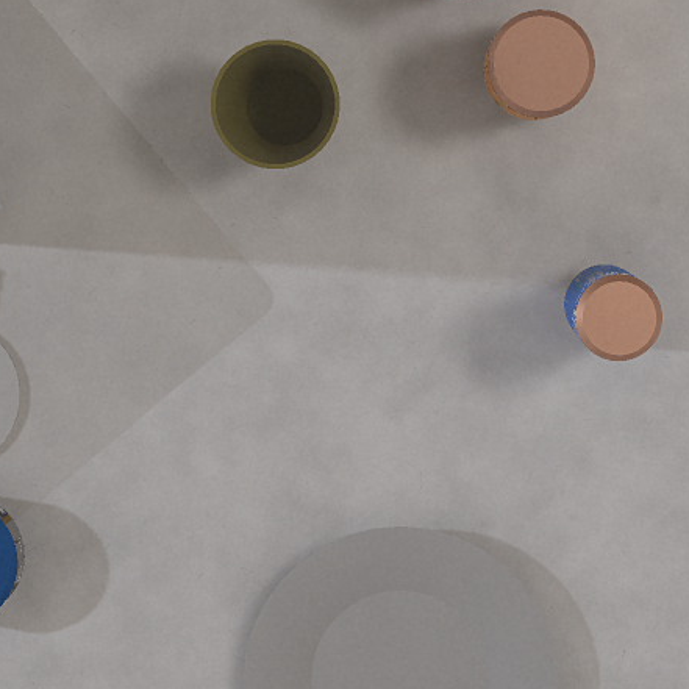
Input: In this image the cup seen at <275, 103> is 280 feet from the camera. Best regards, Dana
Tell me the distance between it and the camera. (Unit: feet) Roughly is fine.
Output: About 5 feet, going by the photo. Is 280 feet a typo?
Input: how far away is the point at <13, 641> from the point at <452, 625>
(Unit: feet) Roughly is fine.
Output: approximately 1 foot
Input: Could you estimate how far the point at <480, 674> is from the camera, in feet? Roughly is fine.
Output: approximately 5 feet
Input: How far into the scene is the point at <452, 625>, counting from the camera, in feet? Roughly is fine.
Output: approximately 5 feet
